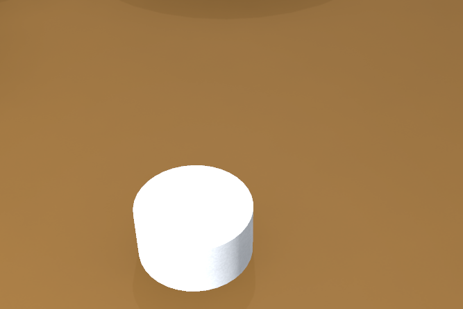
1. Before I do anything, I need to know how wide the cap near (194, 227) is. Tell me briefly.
Just about 4 centimeters.
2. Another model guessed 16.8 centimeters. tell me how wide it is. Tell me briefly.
Something like 4 centimeters.
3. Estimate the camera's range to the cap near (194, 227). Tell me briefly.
26.8 centimeters from the camera.
